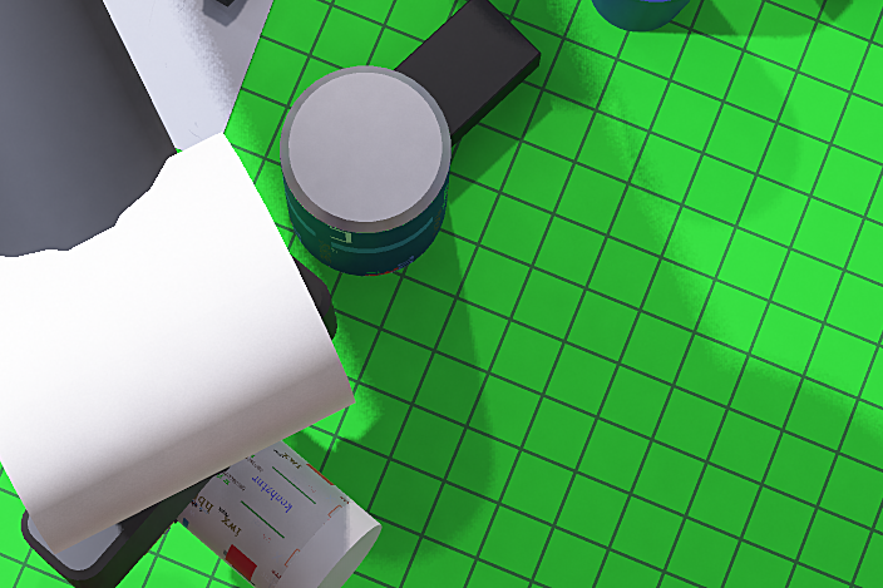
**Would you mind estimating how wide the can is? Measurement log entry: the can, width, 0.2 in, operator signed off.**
Roughly 0.2 ft. The 0.2 in figure must have the wrong number or unit.

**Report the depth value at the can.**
4.2 ft

